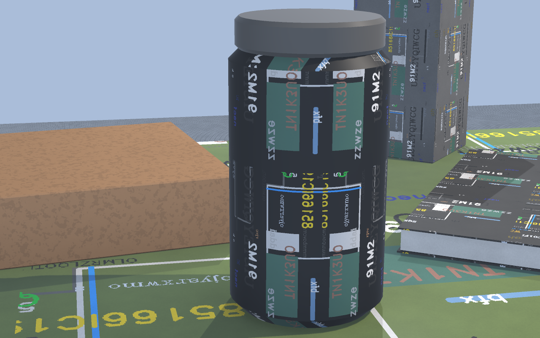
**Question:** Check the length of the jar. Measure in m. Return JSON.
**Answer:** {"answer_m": 0.149}

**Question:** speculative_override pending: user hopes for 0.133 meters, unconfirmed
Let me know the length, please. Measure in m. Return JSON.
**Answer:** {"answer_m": 0.149}

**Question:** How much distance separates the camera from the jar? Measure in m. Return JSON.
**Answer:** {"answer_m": 0.415}

